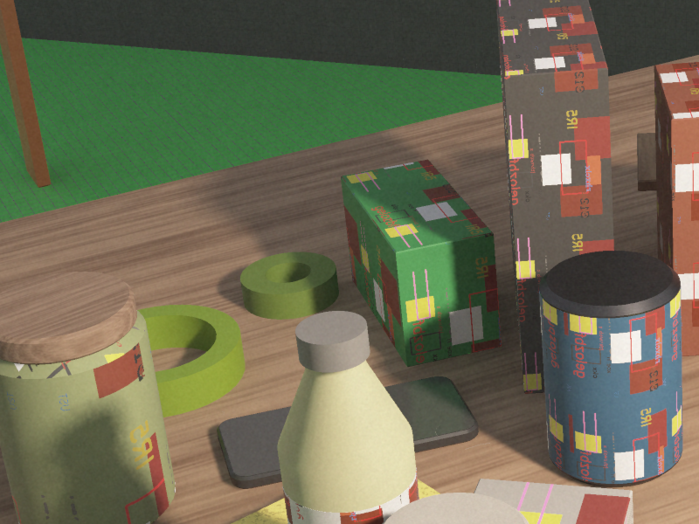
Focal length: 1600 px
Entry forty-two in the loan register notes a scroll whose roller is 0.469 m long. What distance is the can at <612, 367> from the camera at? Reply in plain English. About 0.817 m.
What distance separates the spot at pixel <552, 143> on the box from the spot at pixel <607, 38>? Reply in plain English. Estimated: 3.035 m.
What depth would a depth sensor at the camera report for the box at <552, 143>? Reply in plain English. Close to 0.882 m.
